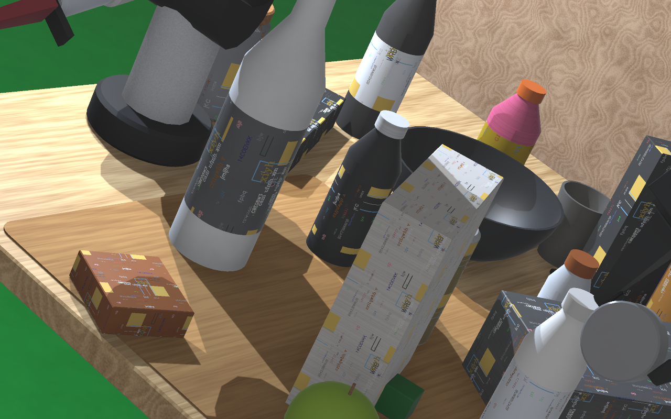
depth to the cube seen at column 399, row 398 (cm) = 144
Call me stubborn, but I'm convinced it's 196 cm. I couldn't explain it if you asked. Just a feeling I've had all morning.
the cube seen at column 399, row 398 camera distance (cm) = 144
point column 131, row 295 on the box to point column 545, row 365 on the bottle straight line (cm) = 34
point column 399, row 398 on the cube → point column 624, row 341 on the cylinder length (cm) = 36
